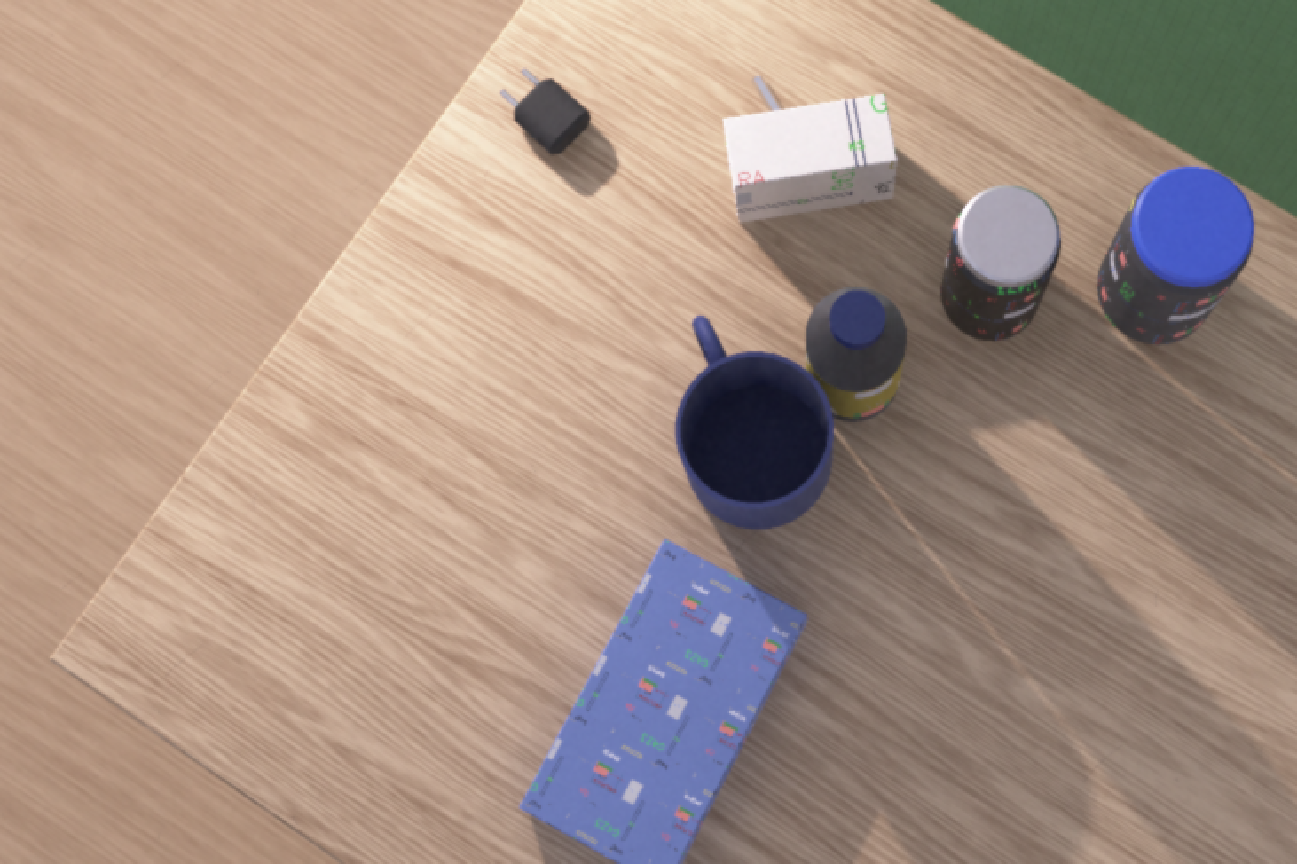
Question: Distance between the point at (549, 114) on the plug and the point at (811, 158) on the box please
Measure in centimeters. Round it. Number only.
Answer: 18

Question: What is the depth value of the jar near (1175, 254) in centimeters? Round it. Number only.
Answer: 120

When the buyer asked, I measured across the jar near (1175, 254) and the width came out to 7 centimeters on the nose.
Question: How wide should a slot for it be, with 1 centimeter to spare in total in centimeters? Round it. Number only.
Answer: 8

